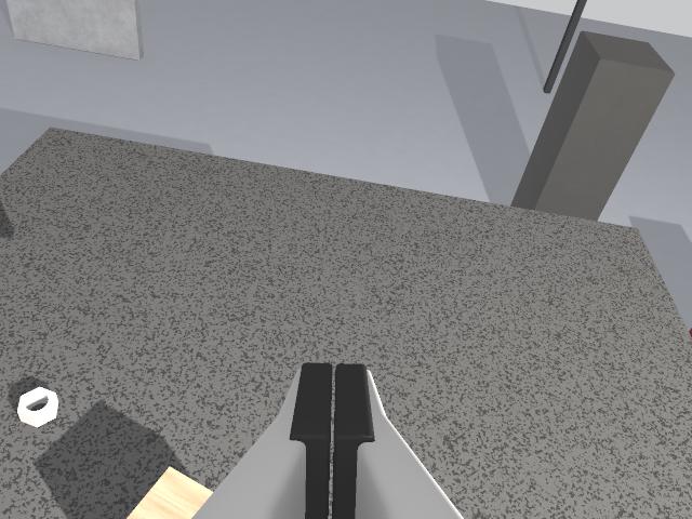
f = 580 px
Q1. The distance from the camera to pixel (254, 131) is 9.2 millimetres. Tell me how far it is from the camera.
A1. That 9.2 millimetres doesn't fit this picture. I'd estimate 2351 millimetres.

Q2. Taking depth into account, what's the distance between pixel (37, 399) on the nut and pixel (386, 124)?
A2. approximately 2386 millimetres

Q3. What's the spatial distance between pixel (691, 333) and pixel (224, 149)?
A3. approximately 1681 millimetres

